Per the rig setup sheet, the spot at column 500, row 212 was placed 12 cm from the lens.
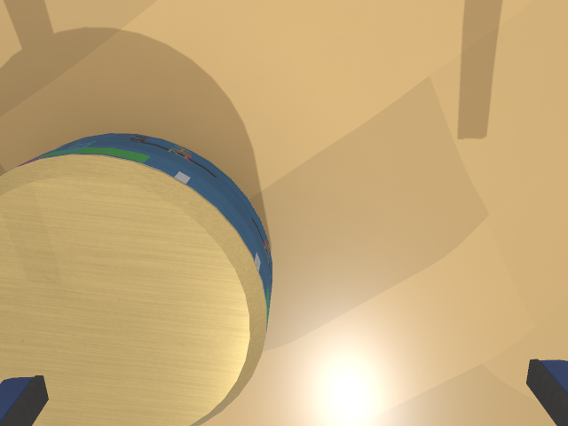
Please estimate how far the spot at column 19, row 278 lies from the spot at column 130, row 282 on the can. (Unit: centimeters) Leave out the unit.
2
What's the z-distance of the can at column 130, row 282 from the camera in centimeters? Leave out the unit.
10
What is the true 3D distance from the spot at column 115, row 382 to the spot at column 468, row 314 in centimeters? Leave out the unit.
9
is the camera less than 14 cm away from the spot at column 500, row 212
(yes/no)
Yes
